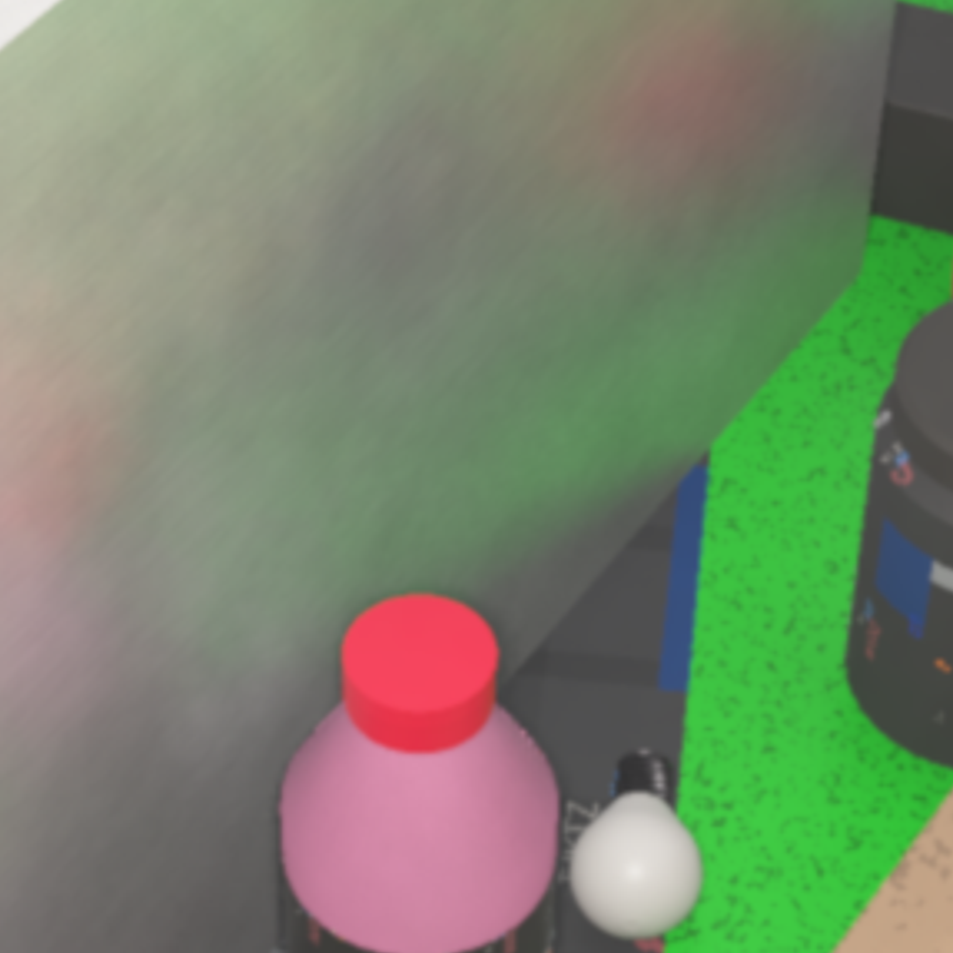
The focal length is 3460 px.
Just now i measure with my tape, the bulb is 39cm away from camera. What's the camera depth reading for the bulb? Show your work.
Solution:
Distance = 39.0 cm (given)
So the depth is 39.0 cm.
